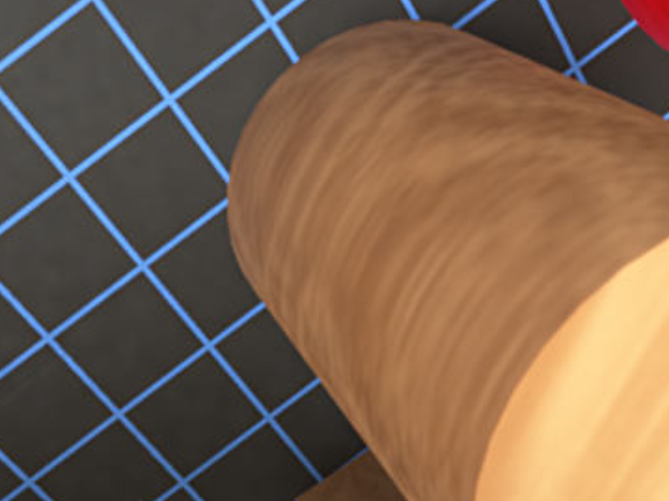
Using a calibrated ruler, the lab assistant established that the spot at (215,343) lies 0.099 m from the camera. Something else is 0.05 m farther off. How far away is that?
0.149 m
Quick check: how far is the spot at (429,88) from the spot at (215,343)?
around 0.034 m
